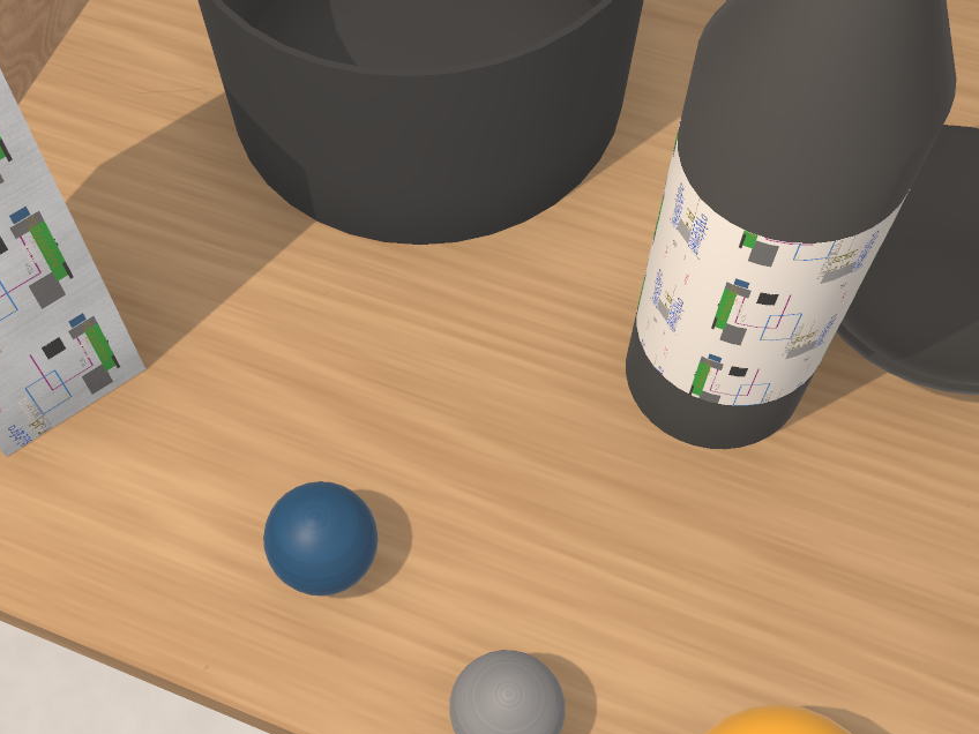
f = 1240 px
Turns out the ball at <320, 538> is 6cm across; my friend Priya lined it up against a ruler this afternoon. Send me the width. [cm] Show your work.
True span = 6.0 cm (from the question)
Answer: 6.0 cm
